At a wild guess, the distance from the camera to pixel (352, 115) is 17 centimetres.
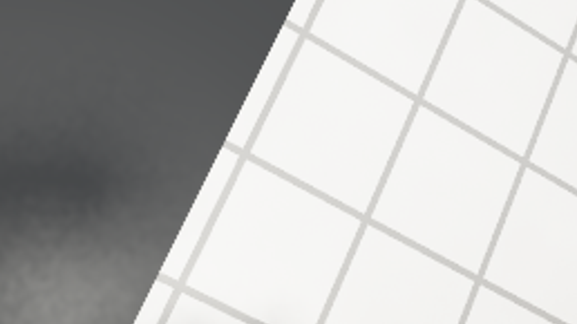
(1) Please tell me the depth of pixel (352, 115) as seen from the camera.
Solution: approximately 21.4 centimetres
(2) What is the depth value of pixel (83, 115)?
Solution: approximately 19.3 centimetres
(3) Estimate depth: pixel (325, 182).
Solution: approximately 20.9 centimetres
